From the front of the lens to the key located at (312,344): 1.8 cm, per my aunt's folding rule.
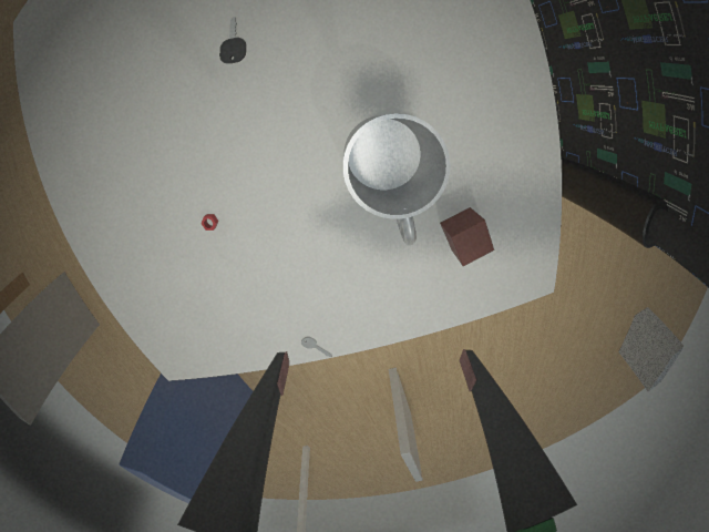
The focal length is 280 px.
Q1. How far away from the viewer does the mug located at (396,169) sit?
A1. I'd say 24.7 cm.

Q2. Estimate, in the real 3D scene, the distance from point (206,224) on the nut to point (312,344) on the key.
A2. I get 20.1 cm.

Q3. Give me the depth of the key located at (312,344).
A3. Roughly 35.6 cm. The 1.8 cm figure must have the wrong number or unit.

